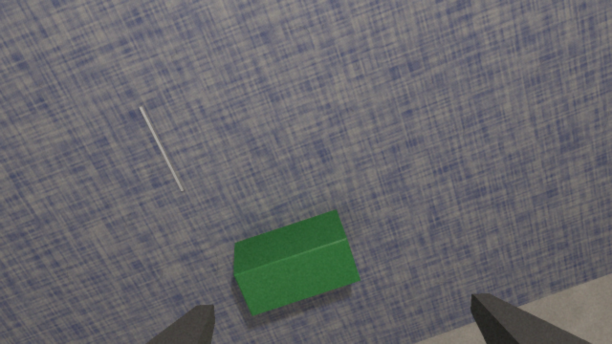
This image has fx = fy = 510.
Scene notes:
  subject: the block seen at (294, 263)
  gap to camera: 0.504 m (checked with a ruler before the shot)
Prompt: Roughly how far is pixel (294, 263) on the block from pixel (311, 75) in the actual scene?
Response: approximately 0.185 m

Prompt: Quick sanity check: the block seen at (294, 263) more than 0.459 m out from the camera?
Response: yes

